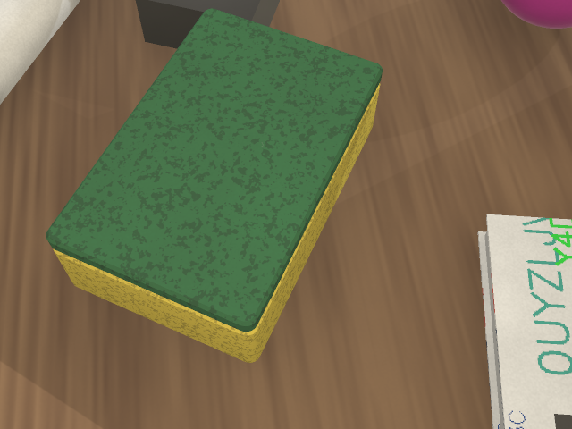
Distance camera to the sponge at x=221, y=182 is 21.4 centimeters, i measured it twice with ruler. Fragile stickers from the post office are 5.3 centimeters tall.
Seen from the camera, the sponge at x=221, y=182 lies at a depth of 21.4 centimeters.
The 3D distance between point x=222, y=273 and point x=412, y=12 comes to 15.7 centimeters.
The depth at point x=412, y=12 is 29.6 centimeters.
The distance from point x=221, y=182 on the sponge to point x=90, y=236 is 4.1 centimeters.
